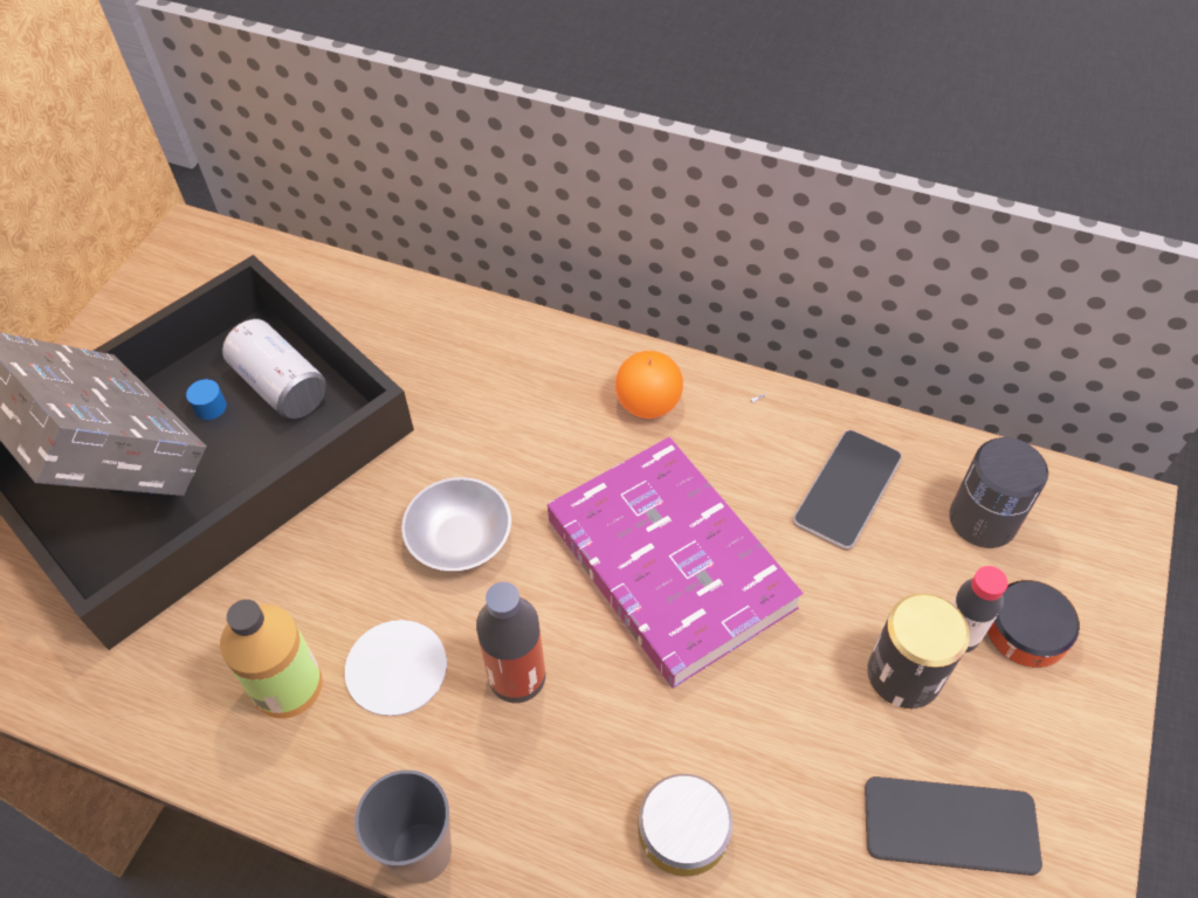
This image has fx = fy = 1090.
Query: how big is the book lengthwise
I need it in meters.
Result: approximately 0.238 m
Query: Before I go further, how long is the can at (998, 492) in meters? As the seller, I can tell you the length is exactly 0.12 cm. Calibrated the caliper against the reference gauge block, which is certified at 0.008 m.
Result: That 0.12 cm doesn't fit this picture. I'd estimate 0.123 m.
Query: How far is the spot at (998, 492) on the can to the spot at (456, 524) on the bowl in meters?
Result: approximately 0.568 m
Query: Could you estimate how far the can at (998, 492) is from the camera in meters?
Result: approximately 1.088 m
